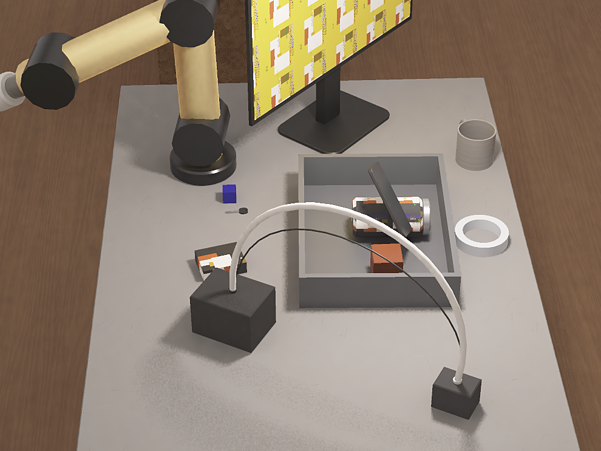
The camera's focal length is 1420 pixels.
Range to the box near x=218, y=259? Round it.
That's 9 feet.

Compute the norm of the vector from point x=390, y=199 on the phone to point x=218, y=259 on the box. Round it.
Close to 1 foot.

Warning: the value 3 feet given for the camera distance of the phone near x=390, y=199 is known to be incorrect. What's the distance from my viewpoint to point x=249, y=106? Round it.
The camera is 9 feet from point x=249, y=106.

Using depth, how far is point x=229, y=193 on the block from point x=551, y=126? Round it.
Straight line: 6 feet.

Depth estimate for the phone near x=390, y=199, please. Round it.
Maybe 9 feet.

